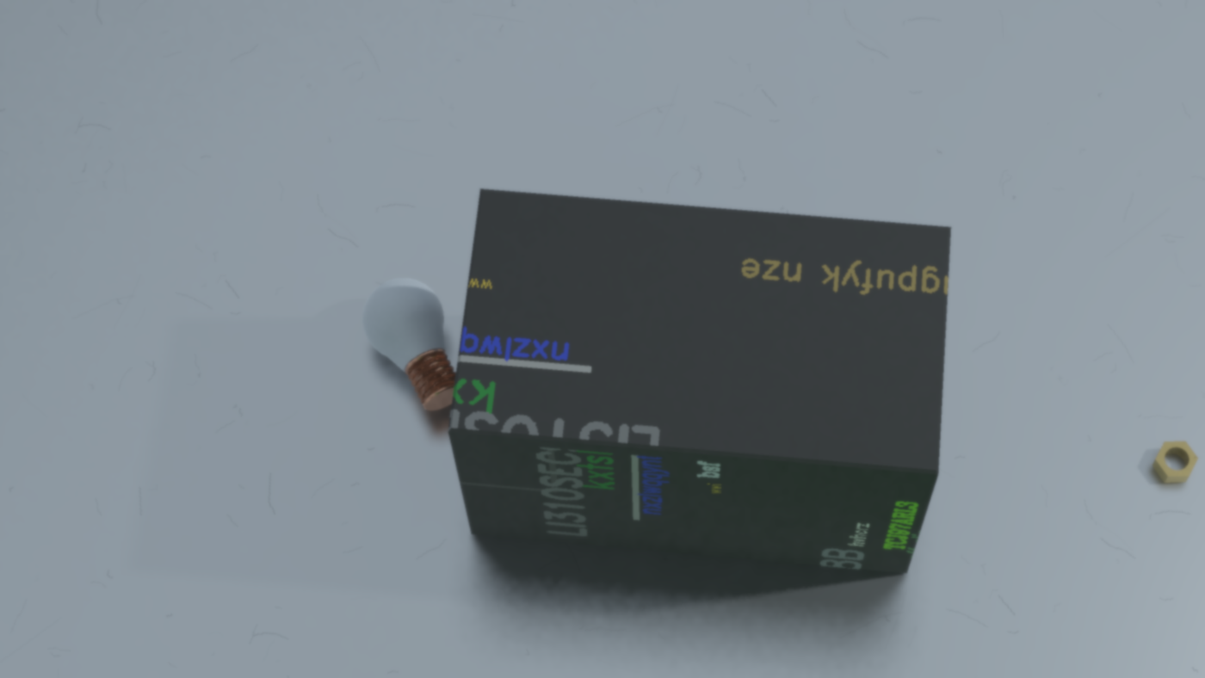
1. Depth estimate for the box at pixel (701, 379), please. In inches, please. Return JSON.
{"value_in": 22.4}
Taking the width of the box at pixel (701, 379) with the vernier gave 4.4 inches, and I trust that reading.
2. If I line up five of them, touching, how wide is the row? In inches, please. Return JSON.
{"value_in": 22}
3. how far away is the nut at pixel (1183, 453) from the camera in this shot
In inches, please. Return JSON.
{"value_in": 25}
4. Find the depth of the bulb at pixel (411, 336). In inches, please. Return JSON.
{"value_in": 25}
